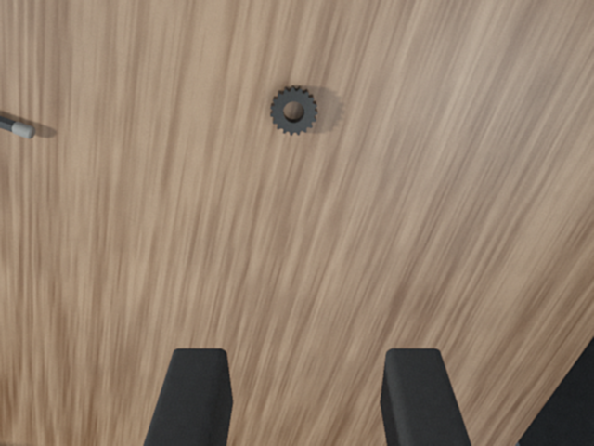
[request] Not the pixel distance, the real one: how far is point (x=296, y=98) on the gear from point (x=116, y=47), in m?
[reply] Roughly 0.115 m
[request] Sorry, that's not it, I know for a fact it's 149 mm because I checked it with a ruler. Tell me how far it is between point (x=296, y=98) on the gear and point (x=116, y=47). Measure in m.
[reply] 0.149 m
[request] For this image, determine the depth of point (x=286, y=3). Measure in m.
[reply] Roughly 0.355 m
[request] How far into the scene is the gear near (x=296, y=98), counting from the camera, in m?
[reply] Roughly 0.377 m
